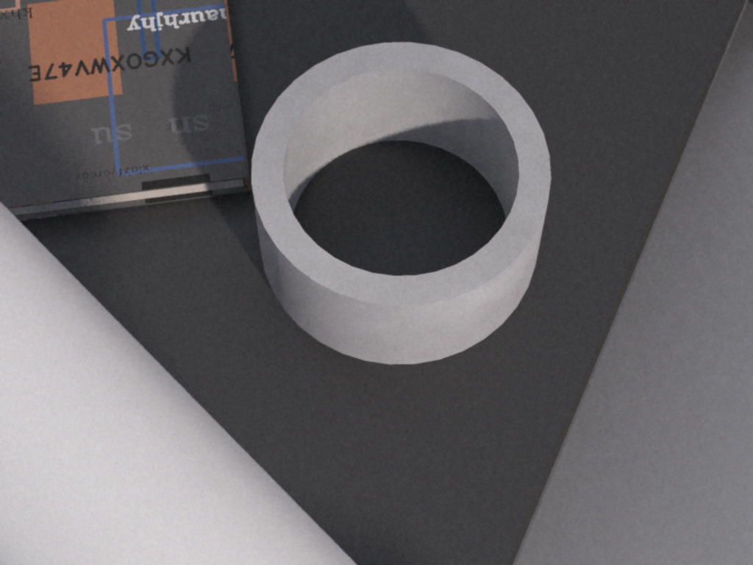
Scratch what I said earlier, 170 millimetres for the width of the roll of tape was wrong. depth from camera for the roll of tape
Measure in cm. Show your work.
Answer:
Physical size ~ 9.3 cm
Edge pixels: (254, 203), (547, 203)
Size in the image = 547 - 254 = 293 px
Focal length ~ 1720 px
Depth = focal length * physical size / size in the image = 1720 * 9.3 / 293 = 54.6 cm
